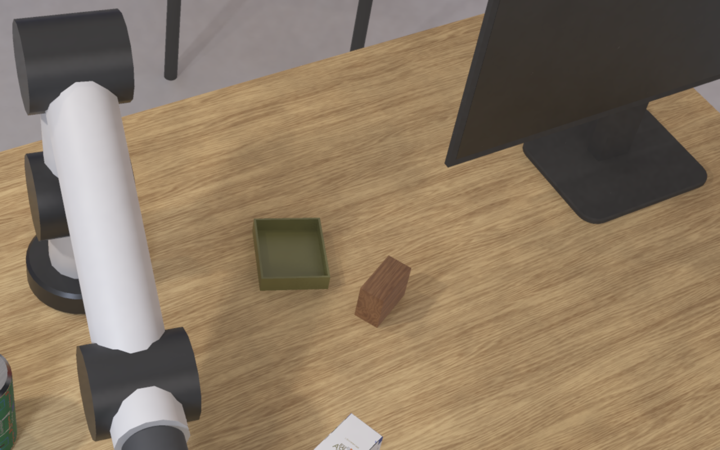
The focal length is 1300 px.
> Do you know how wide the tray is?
9cm
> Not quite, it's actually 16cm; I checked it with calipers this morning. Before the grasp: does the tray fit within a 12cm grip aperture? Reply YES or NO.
NO
